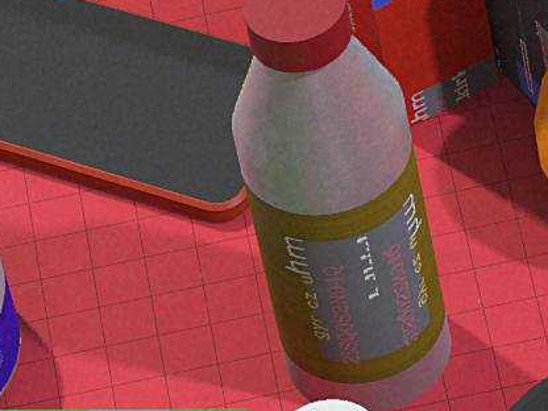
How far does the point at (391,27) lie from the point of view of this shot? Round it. About 6 ft
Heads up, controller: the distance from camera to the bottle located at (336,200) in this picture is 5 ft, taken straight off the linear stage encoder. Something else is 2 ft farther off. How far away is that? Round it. 7 ft
